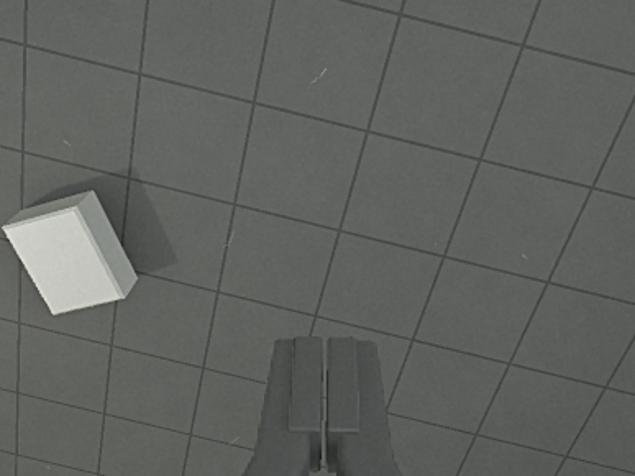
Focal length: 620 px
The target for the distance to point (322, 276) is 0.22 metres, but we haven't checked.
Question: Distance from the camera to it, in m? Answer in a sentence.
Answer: Point (322, 276) sits about 0.281 m away.

